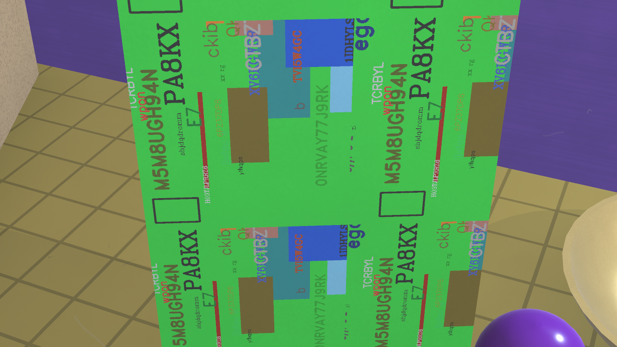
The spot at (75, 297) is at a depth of 35.8 centimeters.
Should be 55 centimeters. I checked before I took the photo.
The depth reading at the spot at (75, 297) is 55 centimeters.
